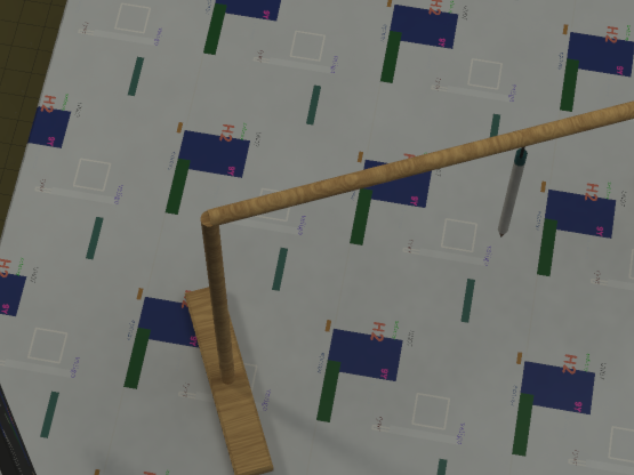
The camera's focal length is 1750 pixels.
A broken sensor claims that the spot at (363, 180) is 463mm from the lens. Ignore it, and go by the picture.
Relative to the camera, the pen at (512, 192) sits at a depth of 1202mm.
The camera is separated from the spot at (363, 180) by 1111mm.
